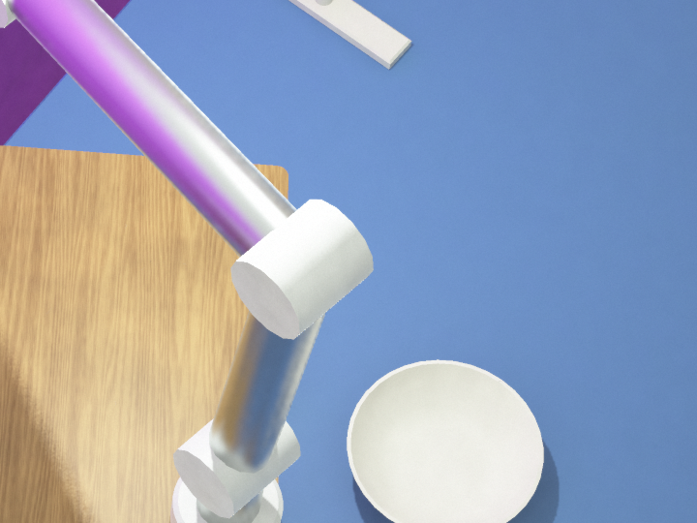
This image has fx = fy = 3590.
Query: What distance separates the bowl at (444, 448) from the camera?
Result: approximately 9.1 ft
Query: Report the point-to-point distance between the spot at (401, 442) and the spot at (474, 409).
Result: approximately 0.2 ft
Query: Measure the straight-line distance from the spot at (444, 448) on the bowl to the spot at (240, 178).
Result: approximately 1.5 ft
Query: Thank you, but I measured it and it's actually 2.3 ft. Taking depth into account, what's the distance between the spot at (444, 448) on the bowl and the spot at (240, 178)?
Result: 2.3 ft
